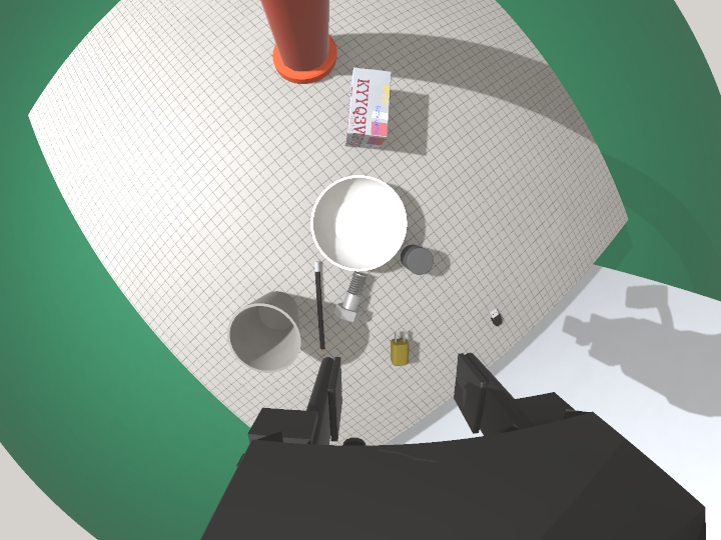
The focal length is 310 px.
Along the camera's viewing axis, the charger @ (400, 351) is 17 in out.
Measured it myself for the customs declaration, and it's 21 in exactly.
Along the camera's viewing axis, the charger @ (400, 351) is 21 in out.
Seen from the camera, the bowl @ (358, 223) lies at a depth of 20 in.
